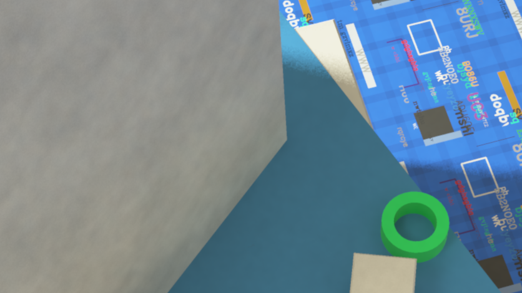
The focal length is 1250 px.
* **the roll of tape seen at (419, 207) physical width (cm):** 5
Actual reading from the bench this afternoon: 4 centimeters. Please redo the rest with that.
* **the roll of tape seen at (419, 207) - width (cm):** 4
